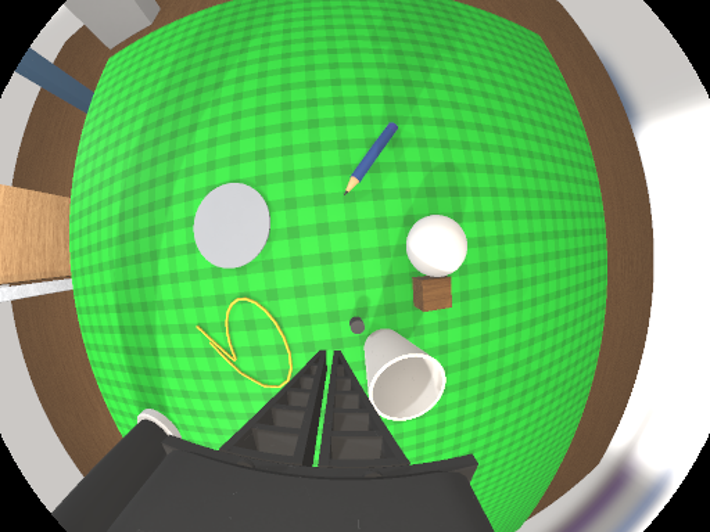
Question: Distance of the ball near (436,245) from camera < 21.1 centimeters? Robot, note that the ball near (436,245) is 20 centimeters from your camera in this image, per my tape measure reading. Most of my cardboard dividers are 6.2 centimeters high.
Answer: yes

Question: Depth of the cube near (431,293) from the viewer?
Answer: 22.9 centimeters

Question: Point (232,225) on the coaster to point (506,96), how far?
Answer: 42.8 centimeters

